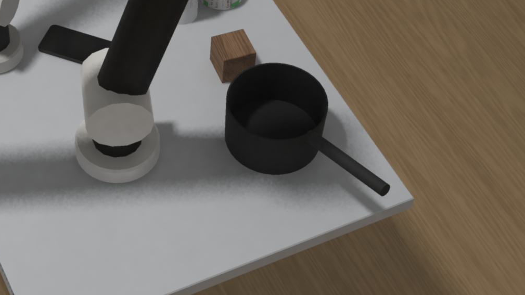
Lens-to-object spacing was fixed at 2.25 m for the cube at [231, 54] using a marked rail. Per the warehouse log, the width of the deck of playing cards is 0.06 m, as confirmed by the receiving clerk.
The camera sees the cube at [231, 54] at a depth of 2.25 m.
